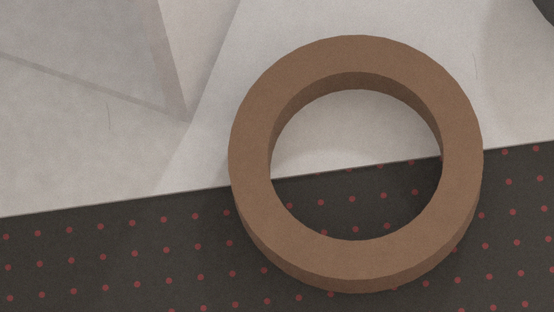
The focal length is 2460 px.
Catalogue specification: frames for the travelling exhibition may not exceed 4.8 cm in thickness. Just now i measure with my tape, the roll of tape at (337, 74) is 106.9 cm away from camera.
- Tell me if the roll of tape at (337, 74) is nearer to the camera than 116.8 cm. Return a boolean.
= True
